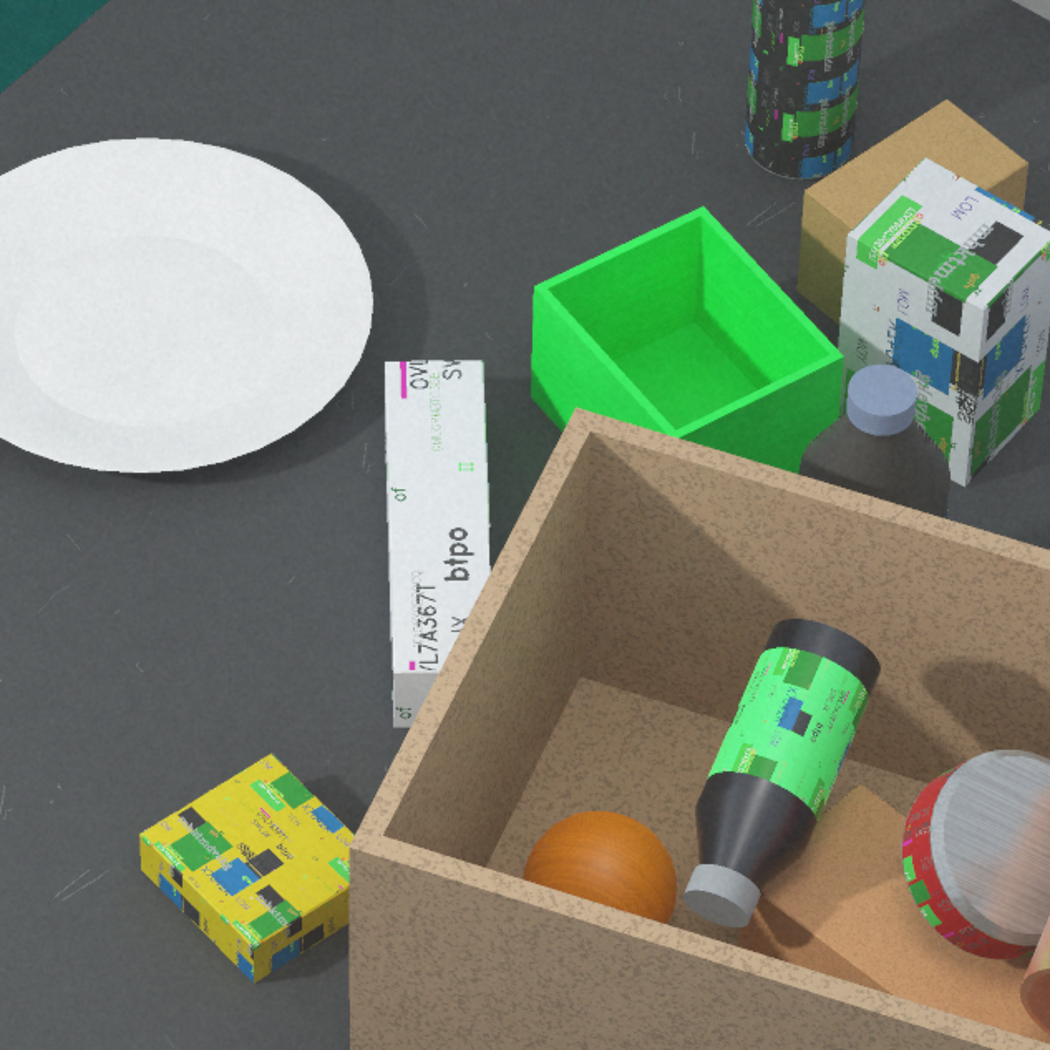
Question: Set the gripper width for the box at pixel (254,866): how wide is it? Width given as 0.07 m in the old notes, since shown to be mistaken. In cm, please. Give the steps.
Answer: Distance from the camera: about 278.6 cm
Endpoints: (195, 800), (329, 934)
Apparent span = sqrt((329 - 195)^2 + (934 - 800)^2) = 190 px
Focal length: about 6400 px
Physical span = distance from the camera * apparent span / focal length = 278.6 * 190 / 6400 = 8.3 cm
